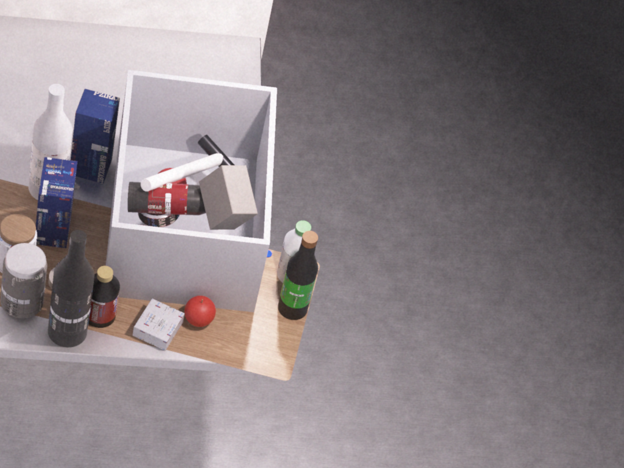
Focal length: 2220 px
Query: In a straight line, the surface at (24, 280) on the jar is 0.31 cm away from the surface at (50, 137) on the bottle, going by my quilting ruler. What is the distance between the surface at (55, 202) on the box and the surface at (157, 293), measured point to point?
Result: Around 0.27 m.
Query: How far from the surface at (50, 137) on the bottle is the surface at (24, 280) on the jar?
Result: That 0.31 cm doesn't fit this picture. I'd estimate 0.31 m.
